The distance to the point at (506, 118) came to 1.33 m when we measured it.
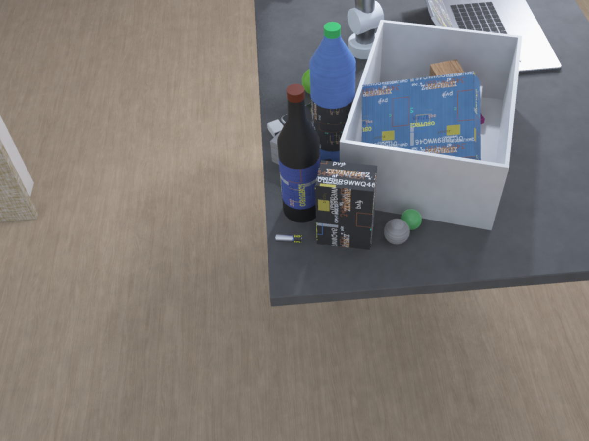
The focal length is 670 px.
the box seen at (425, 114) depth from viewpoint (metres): 1.26
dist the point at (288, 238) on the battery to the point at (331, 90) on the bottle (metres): 0.29
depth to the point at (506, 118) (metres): 1.33
